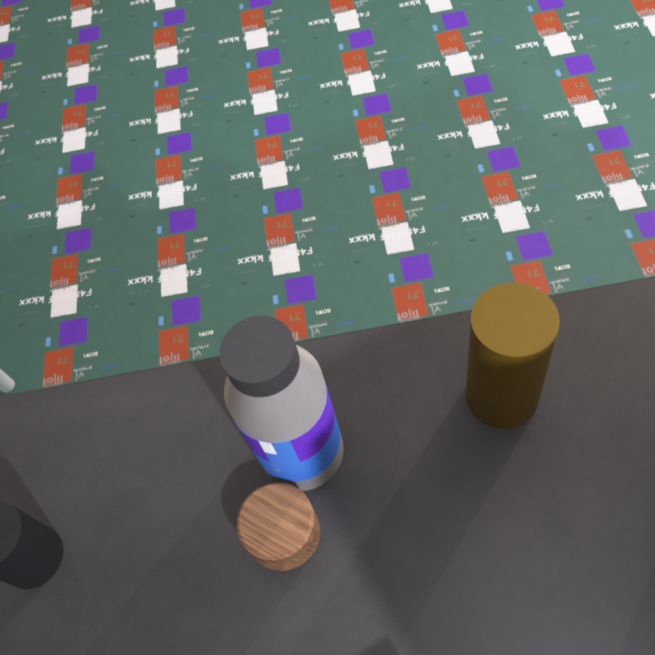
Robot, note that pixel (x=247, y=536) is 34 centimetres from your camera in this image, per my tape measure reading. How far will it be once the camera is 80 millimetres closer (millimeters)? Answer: 260 millimetres
